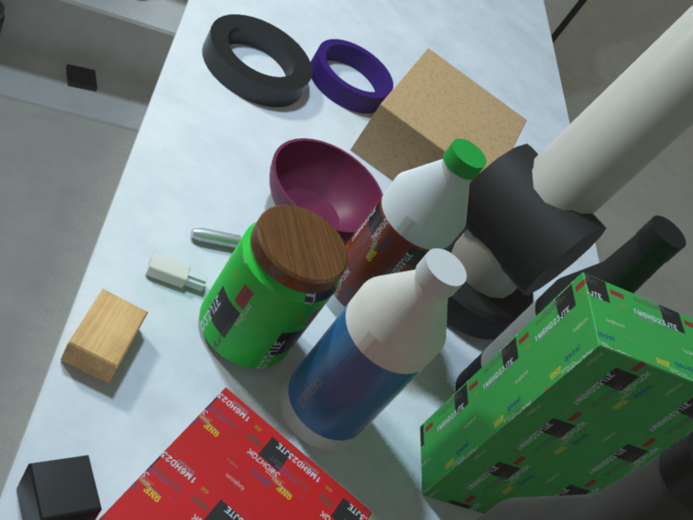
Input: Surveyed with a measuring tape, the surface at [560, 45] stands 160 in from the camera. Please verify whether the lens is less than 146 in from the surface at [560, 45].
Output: no
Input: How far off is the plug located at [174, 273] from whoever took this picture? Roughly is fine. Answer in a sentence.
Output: That's 32 in.
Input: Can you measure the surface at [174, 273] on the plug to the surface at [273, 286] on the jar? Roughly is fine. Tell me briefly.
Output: Straight line: 5 in.
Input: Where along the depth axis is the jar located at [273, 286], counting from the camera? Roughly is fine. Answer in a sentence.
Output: The depth is 29 in.
